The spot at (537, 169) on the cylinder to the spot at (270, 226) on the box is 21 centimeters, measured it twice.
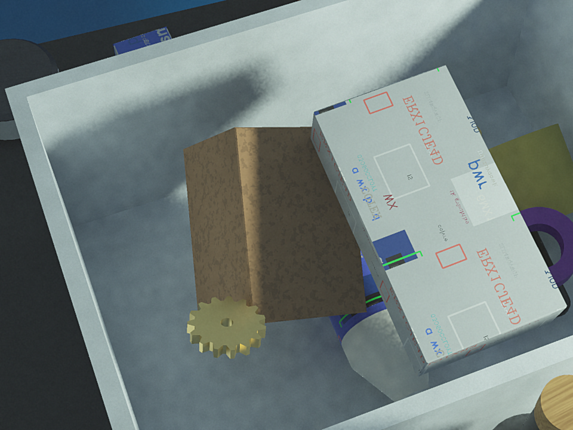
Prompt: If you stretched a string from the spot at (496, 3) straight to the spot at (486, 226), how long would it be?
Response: 23.1 centimeters

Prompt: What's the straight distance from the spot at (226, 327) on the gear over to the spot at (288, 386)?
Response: 13.7 centimeters

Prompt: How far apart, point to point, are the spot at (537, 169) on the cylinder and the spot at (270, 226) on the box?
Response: 21 centimeters

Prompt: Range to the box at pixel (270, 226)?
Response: 68.7 centimeters

